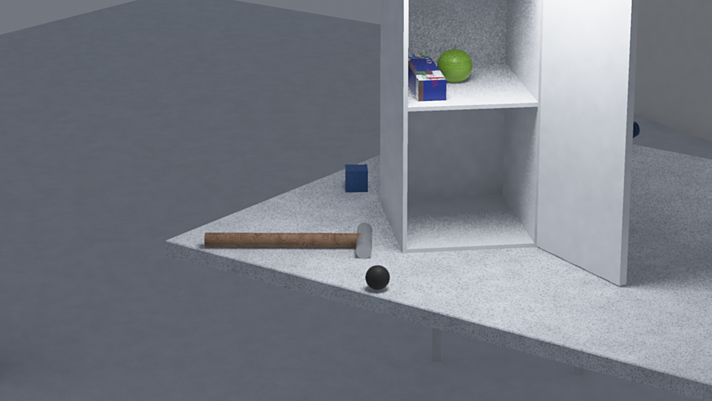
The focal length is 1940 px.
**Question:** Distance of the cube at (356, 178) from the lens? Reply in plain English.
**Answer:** The depth of the cube at (356, 178) is 12 feet.

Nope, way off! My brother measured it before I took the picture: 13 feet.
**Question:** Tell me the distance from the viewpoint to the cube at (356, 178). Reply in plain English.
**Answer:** The depth of the cube at (356, 178) is 13 feet.

